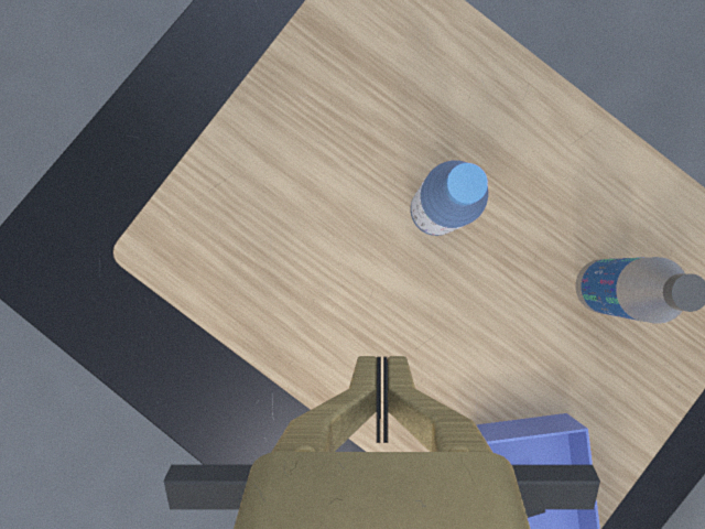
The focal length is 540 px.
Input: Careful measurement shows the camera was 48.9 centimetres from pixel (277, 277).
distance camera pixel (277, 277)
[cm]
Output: 48.9 centimetres
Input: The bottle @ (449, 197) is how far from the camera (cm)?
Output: Around 34.4 centimetres
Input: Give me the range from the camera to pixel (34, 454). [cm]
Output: Around 101.9 centimetres
